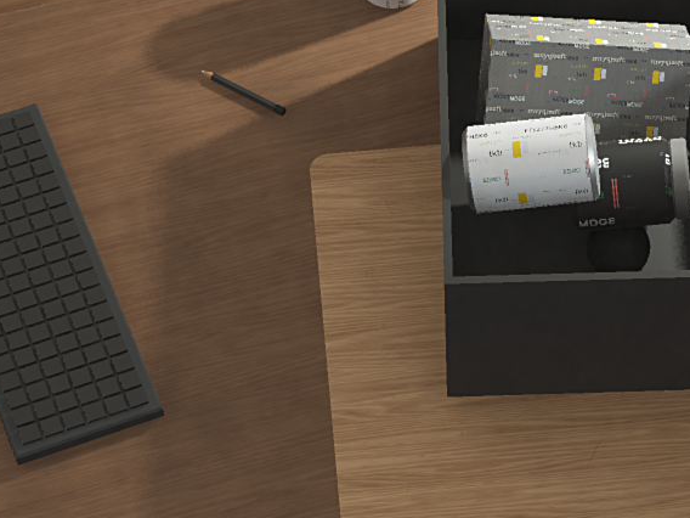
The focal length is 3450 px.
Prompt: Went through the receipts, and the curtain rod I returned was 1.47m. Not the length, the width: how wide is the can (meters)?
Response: Somewhere near 0.07m.

